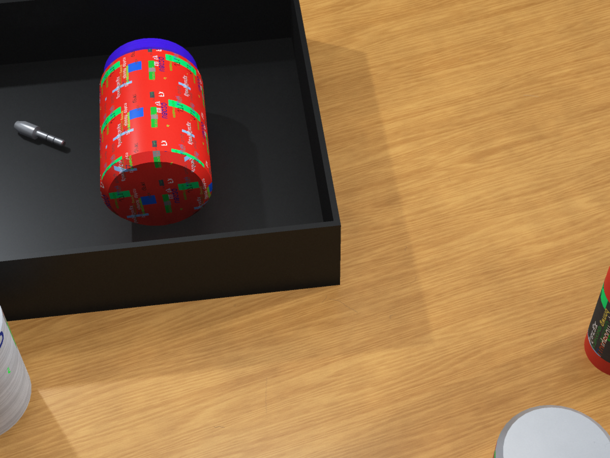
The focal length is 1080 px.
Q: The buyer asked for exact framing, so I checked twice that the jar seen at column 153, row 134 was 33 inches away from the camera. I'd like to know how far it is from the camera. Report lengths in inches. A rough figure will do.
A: Using the given value, 33 inches.
